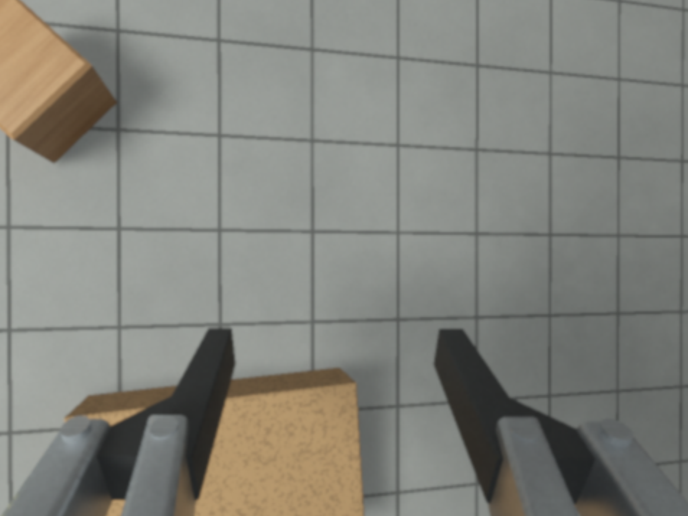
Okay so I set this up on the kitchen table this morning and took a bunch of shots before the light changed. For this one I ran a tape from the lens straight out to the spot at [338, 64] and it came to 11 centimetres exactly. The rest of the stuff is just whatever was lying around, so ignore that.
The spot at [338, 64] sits 11 centimetres from the camera.
